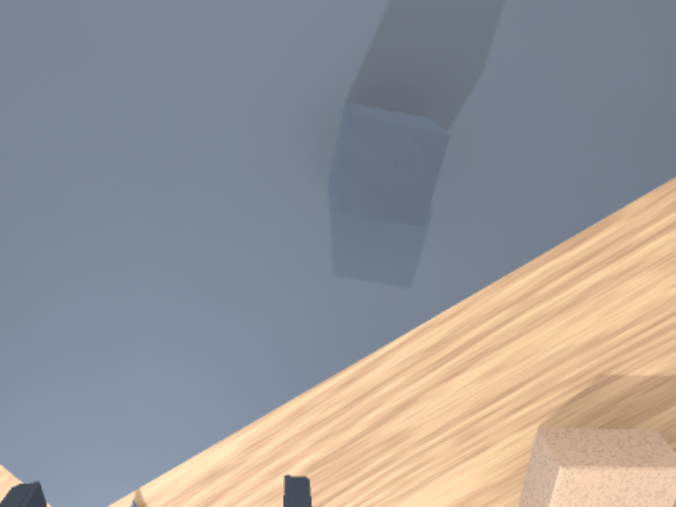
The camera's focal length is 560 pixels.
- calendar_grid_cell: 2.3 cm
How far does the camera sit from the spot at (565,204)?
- ~19.5 cm
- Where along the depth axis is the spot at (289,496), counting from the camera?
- ~11.6 cm
